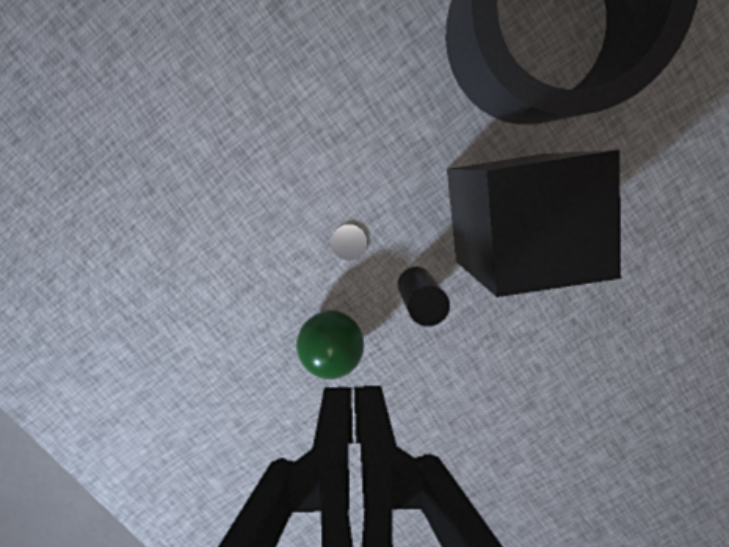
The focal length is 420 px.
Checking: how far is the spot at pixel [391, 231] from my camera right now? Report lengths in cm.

25.2cm

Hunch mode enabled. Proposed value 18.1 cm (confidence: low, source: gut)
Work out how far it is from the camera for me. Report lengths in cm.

25.2cm

